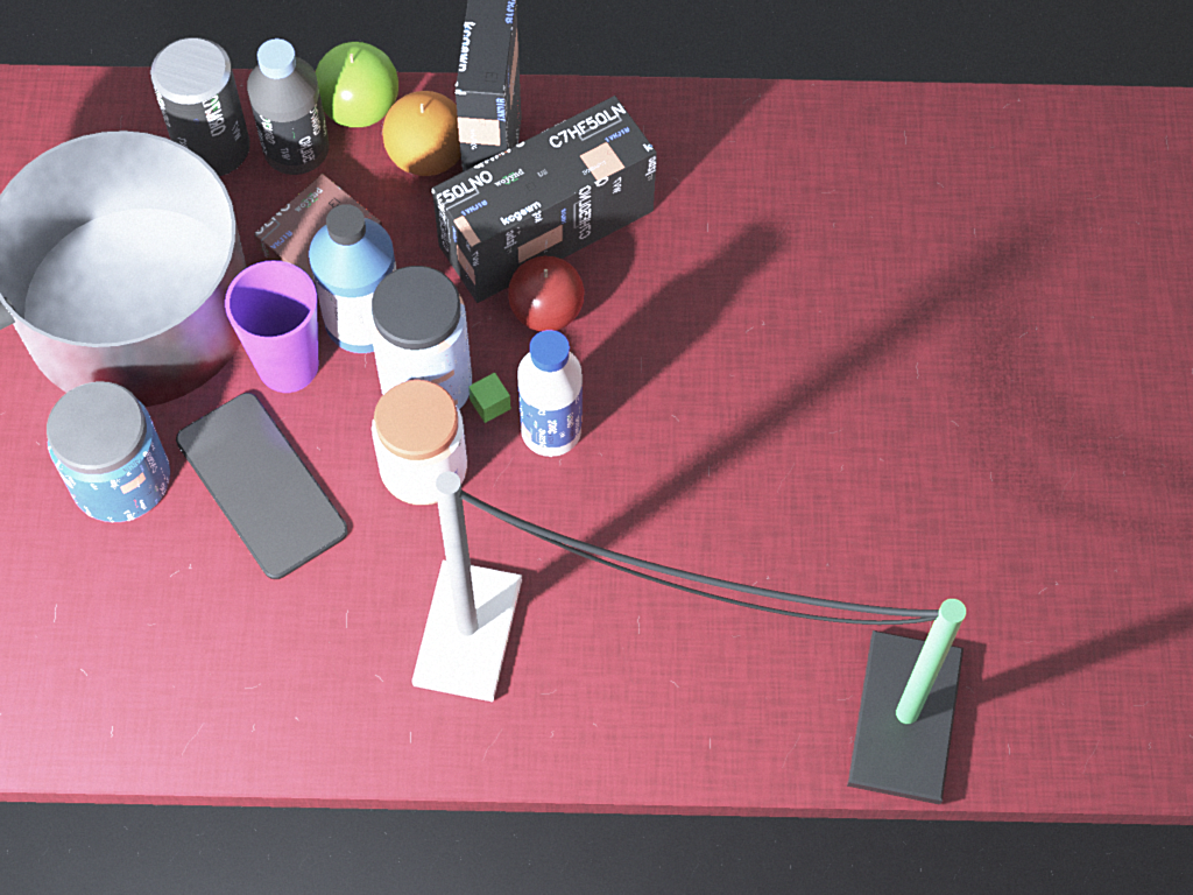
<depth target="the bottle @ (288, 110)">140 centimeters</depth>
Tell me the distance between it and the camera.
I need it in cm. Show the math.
Depth = 140.0 cm (from the question)
There's nothing to calculate: the depth is 140.0 cm.
